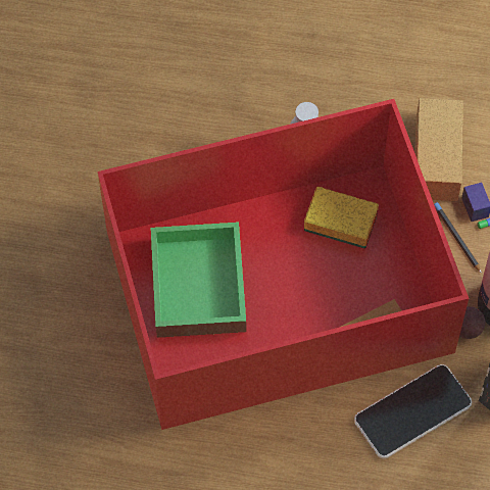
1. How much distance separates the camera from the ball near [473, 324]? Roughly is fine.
Maybe 235 cm.
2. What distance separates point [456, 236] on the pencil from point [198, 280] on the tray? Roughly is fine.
I get 36 cm.
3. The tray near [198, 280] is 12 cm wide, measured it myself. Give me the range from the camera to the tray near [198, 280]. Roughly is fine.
It's 237 cm away.
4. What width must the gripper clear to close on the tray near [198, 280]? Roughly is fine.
Based on your figure, 12 cm.
